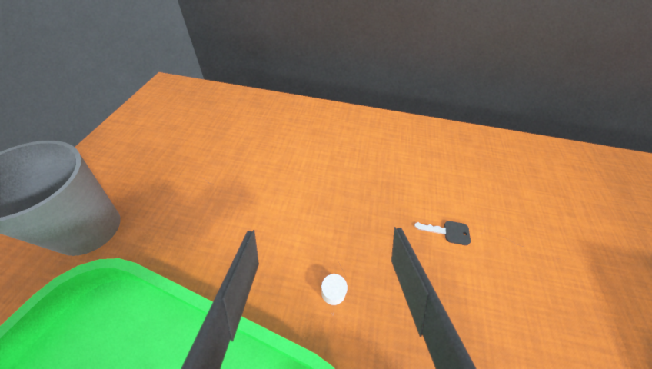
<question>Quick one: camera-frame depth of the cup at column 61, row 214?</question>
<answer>19 centimetres.</answer>
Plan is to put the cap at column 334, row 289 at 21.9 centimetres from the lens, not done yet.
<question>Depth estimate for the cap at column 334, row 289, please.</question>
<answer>21.1 centimetres.</answer>
